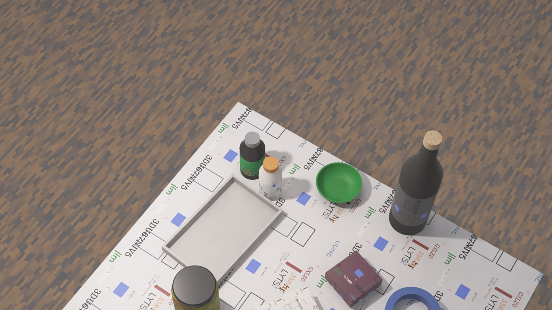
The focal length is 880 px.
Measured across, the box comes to 0.08 metres.
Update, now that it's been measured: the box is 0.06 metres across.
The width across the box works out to 0.06 metres.
